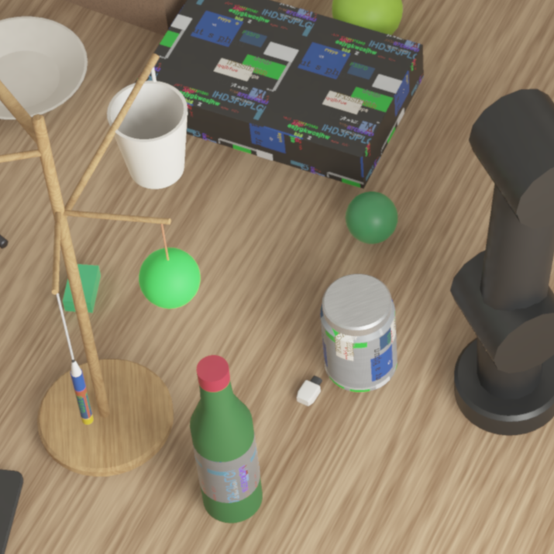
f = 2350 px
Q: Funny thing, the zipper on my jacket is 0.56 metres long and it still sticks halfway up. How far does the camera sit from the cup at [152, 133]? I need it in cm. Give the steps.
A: True size: about 10.0 cm
Edges: (147, 187), (153, 82)
Size in pixels = sqrt((153 - 147)^2 + (187 - 82)^2) = 105 px
Distance from the camera = focal length * true size / size in pixels = 2350 * 10.0 / 105 = 223.8 cm
